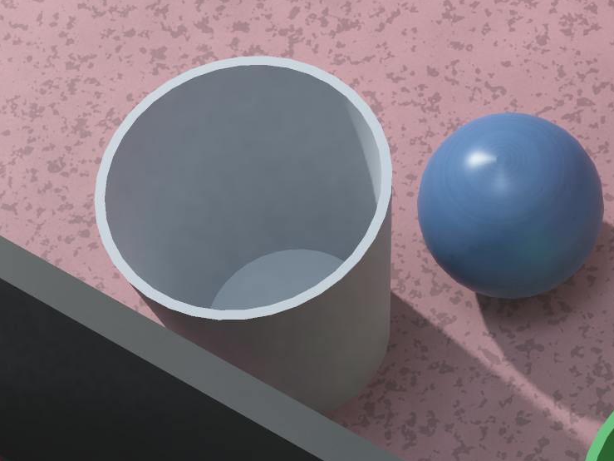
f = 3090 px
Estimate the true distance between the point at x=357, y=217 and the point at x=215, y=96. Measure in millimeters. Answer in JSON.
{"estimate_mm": 62}
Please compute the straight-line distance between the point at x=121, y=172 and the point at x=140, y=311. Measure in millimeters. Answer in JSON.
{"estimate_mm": 87}
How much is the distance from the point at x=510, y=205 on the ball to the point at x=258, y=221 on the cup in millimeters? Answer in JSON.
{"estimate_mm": 89}
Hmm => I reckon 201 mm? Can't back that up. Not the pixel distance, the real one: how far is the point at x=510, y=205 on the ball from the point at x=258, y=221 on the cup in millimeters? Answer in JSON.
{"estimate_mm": 89}
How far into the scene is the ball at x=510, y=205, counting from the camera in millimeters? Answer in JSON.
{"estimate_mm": 914}
